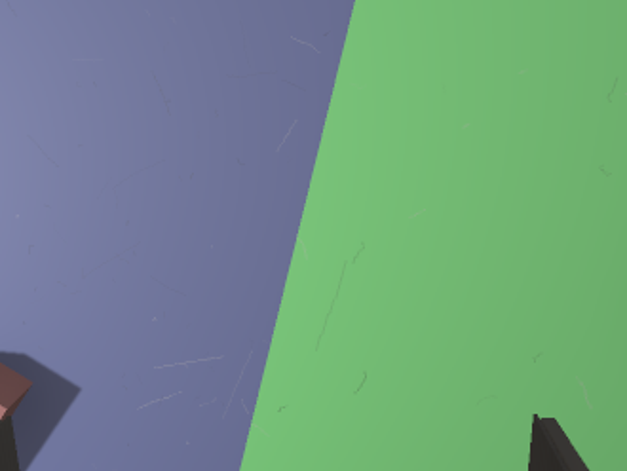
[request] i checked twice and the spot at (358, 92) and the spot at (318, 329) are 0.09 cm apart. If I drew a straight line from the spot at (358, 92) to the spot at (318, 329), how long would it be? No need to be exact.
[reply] About 0.09 m, going by the photo. Is 0.09 cm a typo?
